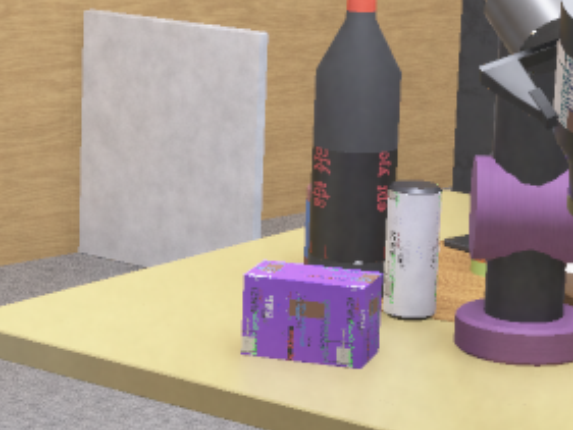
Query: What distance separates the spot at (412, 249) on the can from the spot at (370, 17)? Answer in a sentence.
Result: The 3D distance between the spot at (412, 249) on the can and the spot at (370, 17) comes to 0.24 m.
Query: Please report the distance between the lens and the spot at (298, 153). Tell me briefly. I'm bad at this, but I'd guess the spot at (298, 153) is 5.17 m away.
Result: The depth of the spot at (298, 153) is 5.63 m.
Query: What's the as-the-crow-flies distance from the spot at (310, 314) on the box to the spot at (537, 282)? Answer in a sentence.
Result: The direct distance between the spot at (310, 314) on the box and the spot at (537, 282) works out to 0.22 m.
